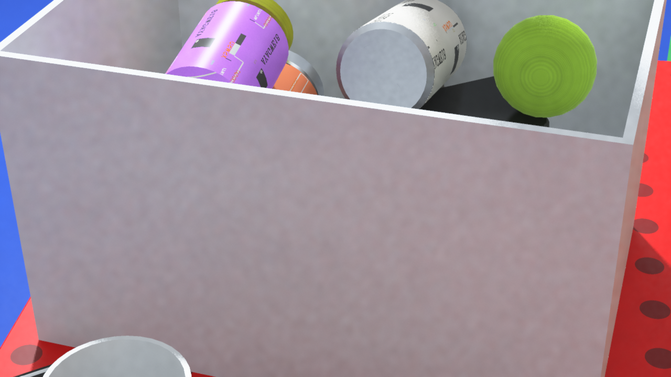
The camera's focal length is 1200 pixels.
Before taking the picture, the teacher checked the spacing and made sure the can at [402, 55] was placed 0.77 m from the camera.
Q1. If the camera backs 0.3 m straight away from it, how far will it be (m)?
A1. 1.07 m.

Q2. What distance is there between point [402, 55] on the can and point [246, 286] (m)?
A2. Approx. 0.178 m.

